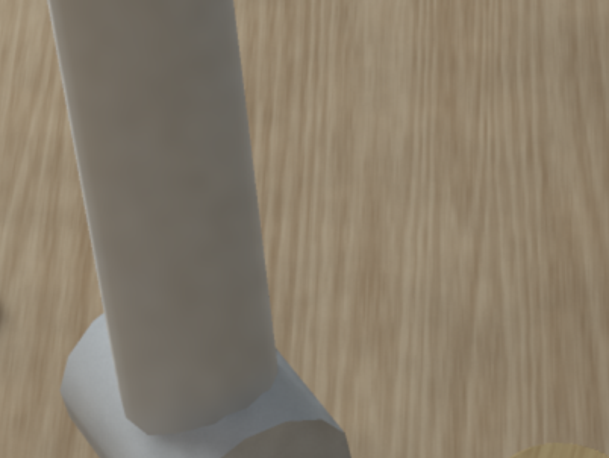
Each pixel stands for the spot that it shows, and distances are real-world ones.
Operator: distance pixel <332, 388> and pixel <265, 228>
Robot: 9.7 cm
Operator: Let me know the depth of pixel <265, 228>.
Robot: 137.4 cm
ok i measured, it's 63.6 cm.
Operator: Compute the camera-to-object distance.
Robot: 63.6 cm
